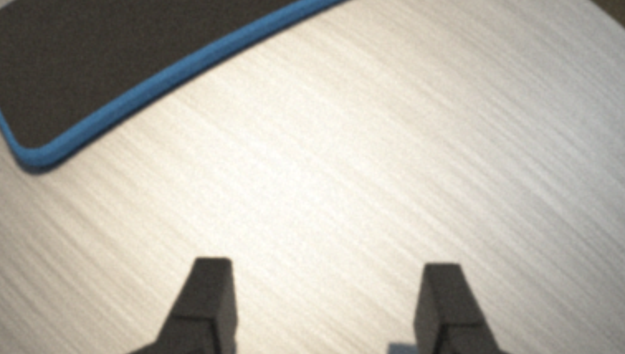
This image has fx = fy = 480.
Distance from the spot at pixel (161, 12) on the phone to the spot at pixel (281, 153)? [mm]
About 67 mm.
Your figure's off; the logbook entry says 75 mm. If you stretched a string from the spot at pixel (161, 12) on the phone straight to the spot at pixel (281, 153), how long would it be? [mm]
75 mm.
